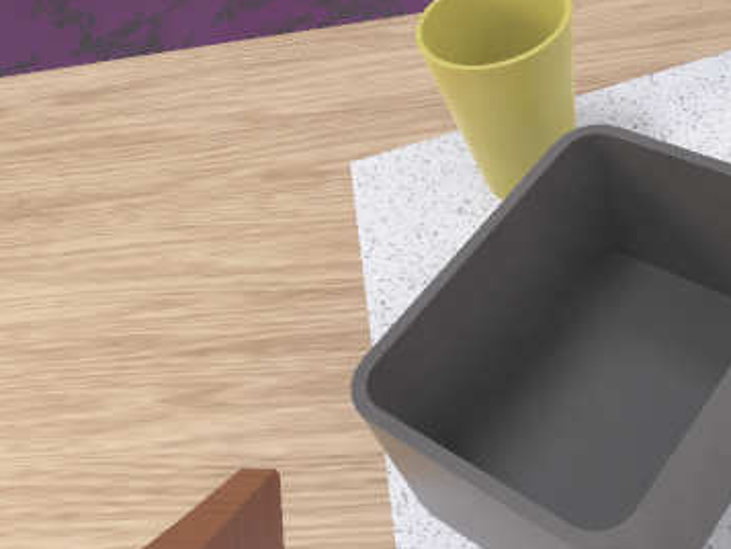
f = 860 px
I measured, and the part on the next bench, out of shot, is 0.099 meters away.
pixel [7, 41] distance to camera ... 2.72 meters
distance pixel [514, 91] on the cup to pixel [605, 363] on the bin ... 0.13 meters
